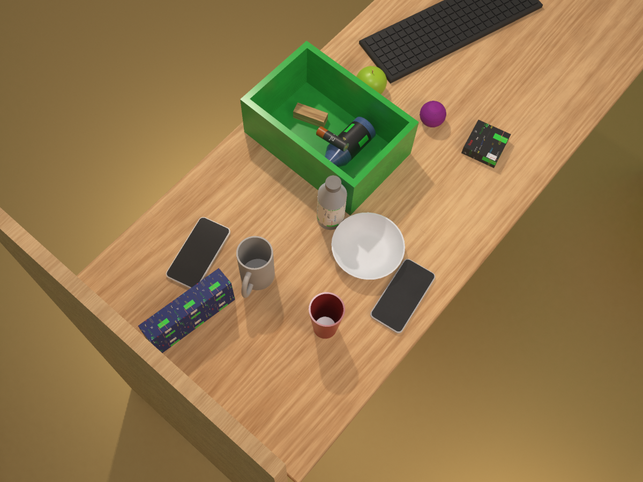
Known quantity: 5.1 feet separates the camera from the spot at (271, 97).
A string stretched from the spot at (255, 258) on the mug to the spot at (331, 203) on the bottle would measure 0.6 feet.
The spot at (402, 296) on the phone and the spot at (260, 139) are 1.5 feet apart.
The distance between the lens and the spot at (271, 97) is 5.1 feet.
